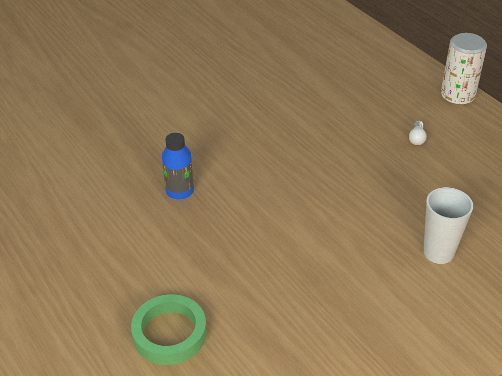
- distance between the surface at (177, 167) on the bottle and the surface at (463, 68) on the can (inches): 22.2
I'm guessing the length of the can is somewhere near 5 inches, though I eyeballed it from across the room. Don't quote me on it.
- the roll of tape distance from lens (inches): 42.8
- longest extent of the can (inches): 5.3
